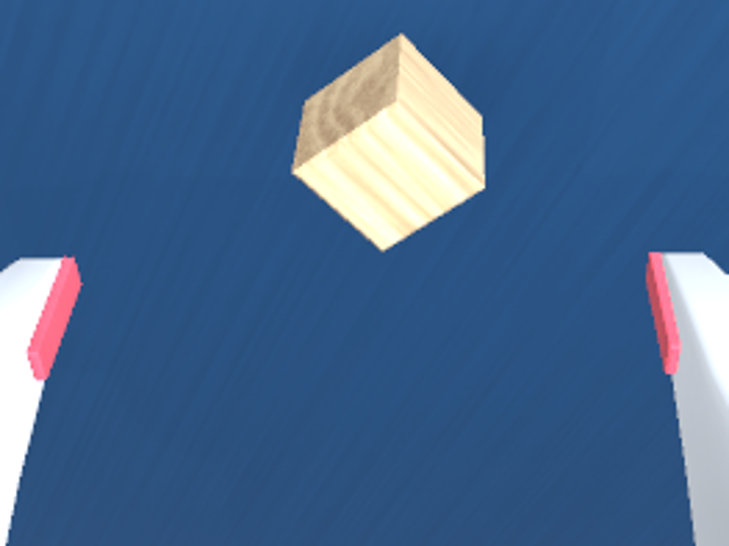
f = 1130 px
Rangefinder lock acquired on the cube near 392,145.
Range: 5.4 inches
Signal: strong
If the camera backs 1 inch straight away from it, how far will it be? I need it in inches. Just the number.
6.4
